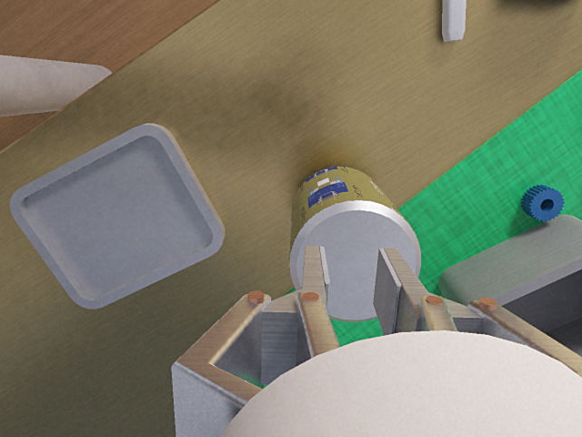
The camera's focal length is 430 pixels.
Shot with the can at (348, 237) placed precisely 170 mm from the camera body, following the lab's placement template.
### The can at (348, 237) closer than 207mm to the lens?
yep

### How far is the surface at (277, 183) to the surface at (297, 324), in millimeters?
168mm

